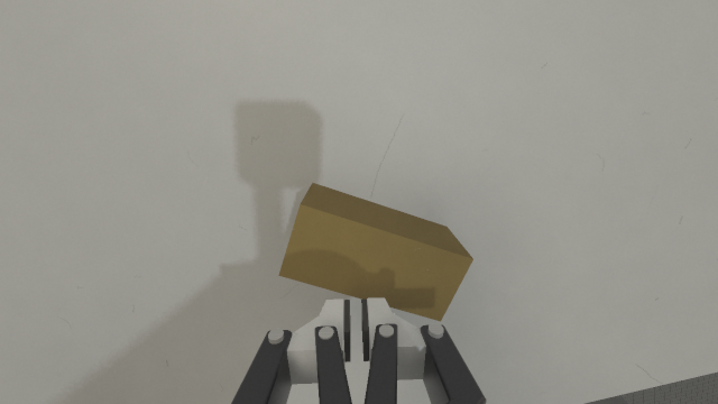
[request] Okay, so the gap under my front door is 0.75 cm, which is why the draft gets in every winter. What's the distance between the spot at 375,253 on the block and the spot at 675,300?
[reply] roughly 22 cm
